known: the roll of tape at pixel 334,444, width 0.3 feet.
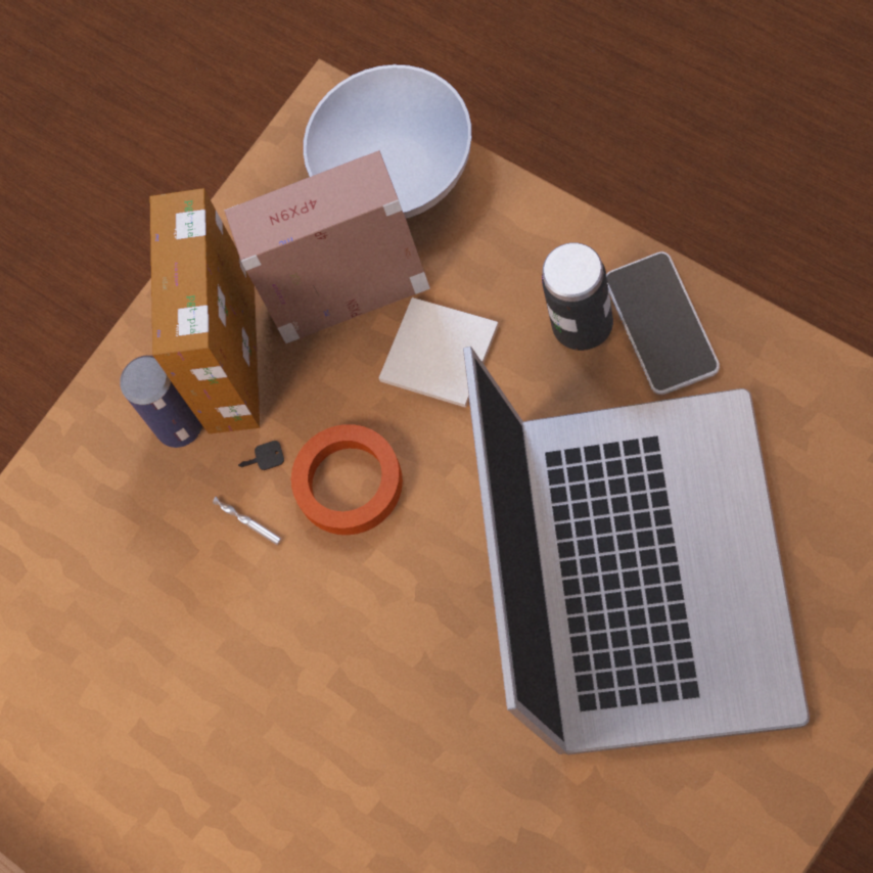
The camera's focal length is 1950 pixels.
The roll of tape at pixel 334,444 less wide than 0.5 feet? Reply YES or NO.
YES
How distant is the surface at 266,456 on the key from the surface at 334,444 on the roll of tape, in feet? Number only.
0.2
